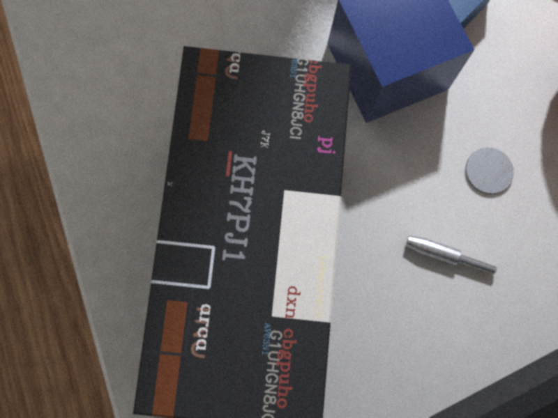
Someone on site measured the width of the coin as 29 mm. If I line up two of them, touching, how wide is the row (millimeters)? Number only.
58
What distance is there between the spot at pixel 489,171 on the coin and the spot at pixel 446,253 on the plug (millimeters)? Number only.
60
